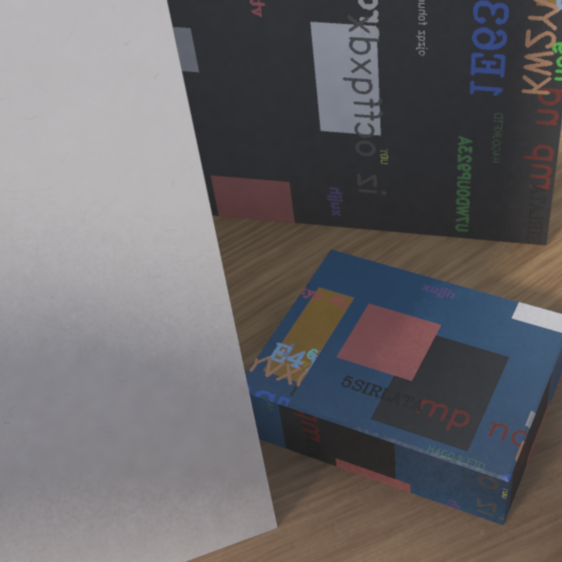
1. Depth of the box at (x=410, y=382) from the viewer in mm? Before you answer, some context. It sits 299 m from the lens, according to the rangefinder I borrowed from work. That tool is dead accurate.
I think there's been a mix-up: it looks like 299 millimetres, not 299 m.
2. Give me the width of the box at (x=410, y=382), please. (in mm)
~93 millimetres
